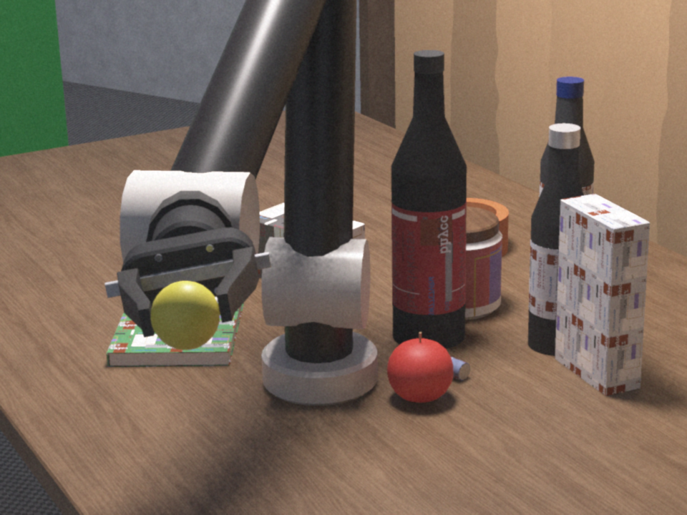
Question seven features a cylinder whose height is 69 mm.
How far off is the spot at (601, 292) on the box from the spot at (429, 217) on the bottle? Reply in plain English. Measured in 3D, the distance from the spot at (429, 217) on the bottle to the spot at (601, 292) on the box is 189 mm.
